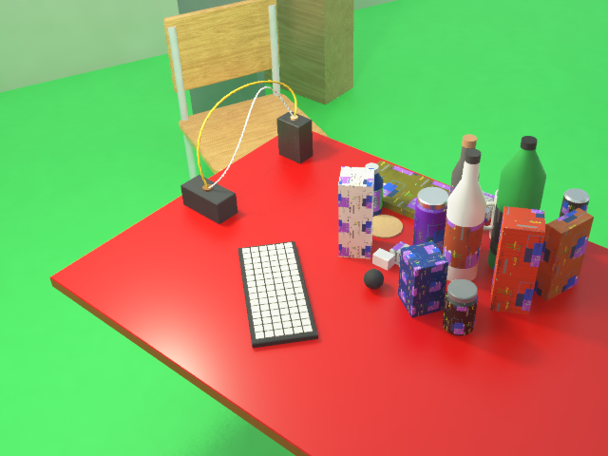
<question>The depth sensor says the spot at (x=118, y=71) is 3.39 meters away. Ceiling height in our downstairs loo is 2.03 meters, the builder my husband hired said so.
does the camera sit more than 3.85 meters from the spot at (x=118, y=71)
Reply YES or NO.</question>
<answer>NO</answer>
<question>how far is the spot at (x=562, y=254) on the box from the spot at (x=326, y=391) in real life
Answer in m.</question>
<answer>0.43 meters</answer>
